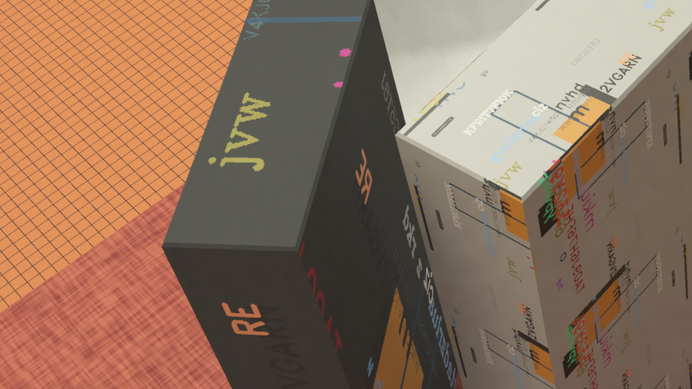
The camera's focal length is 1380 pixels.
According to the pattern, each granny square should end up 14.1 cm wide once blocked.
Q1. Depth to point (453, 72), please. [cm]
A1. Its depth is about 58.1 centimetres.

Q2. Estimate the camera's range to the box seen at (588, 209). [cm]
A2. About 33.4 centimetres from the camera.

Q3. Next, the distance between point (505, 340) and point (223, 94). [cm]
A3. Approximately 9.9 centimetres.

